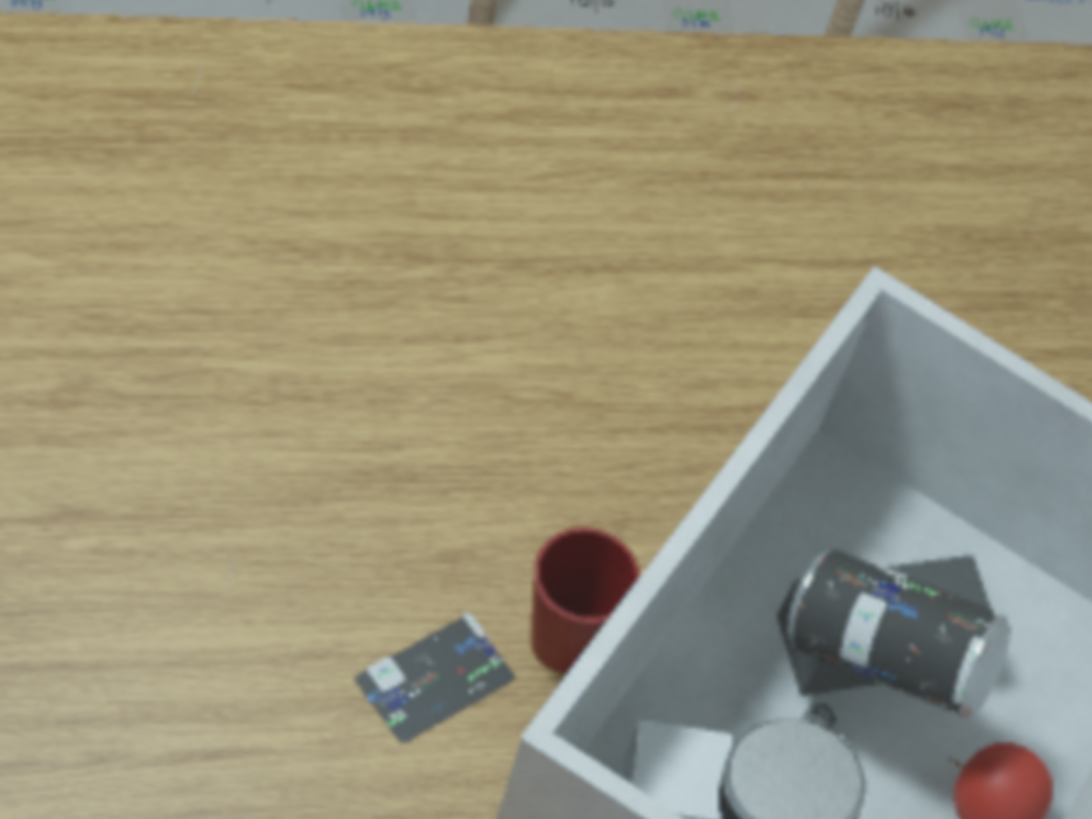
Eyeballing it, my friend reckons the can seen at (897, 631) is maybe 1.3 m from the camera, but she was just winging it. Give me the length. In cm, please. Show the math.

Depth ≈ 139.9 cm
Edge pixels: (801, 592), (999, 671)
Size in pixels = √((999 − 801)² + (671 − 592)²) = 213 px
Focal length ≈ 2350 px
Physical size = depth × size in pixels ÷ focal length = 139.9 × 213 ÷ 2350 = 12.7 cm
